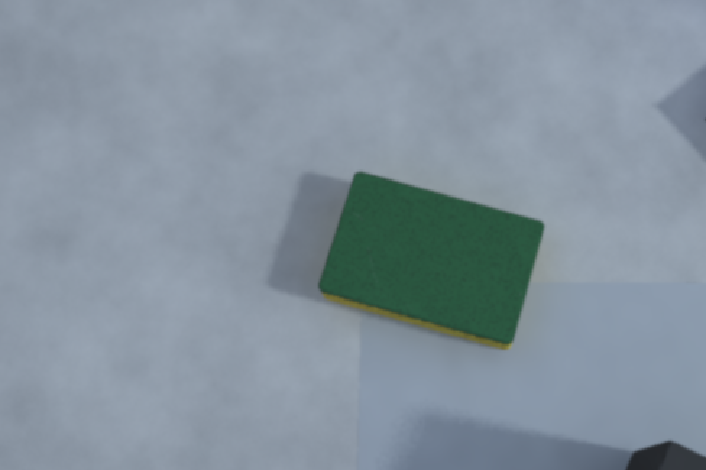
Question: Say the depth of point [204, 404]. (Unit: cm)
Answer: 54.7

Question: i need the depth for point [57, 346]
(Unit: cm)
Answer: 56.3

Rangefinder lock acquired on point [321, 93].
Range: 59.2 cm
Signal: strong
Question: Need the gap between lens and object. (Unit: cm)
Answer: 59.2

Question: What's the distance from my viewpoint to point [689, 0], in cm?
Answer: 58.8

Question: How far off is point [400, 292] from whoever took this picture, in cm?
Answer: 52.8

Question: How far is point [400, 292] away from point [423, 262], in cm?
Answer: 2.1

